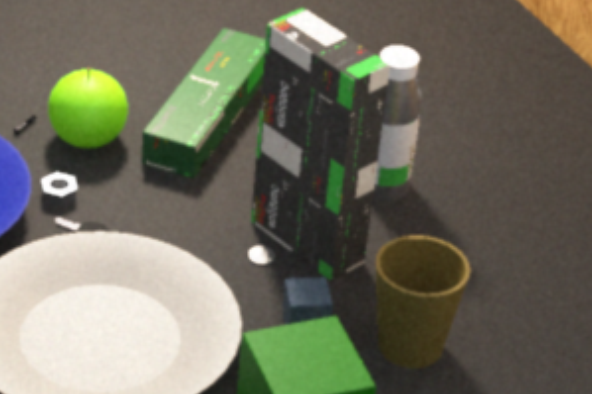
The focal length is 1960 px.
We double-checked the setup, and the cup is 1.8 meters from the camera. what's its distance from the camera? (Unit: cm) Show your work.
Depth = 180.0 cm (as stated)
There's nothing to calculate: the depth is 180.0 cm.
